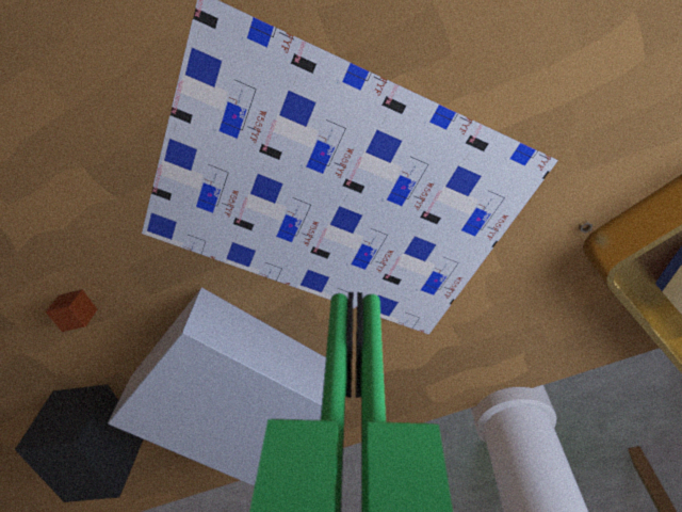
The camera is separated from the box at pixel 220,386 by 18 in.
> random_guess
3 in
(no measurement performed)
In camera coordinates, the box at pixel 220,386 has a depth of 18 in.
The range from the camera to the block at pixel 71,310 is 18 in.
